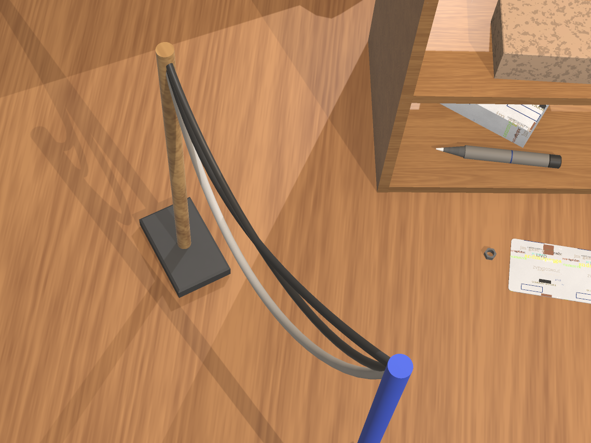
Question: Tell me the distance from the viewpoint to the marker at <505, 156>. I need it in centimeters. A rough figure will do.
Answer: 101 centimetres.

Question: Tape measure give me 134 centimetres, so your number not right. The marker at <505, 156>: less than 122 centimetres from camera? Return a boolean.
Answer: False

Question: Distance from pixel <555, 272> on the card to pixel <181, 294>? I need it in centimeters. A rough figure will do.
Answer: 46 centimetres.

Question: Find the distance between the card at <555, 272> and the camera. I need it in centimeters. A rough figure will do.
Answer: 130 centimetres.

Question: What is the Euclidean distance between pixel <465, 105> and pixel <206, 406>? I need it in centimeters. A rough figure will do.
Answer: 51 centimetres.

